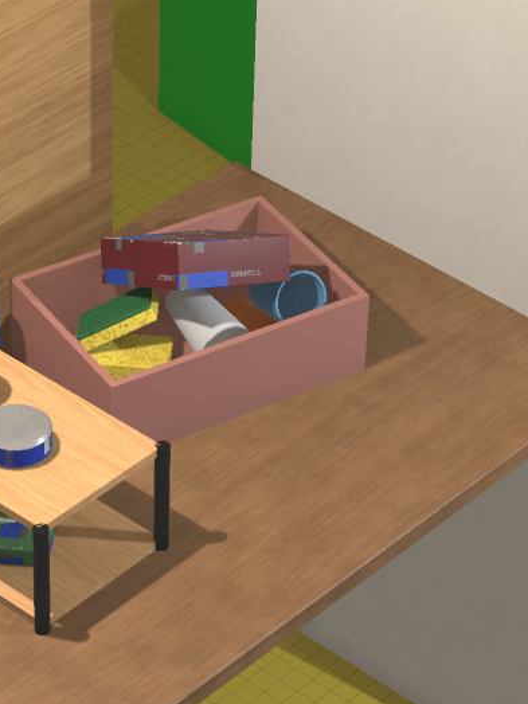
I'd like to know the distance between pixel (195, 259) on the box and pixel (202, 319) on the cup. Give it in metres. 0.12 meters.
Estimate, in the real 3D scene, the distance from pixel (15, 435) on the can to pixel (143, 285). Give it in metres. 0.39 meters.
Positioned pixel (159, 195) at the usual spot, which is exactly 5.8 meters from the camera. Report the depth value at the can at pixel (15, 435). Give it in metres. 3.56 meters.
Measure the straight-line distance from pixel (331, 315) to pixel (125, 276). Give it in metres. 0.27 meters.
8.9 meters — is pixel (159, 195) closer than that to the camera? Yes.
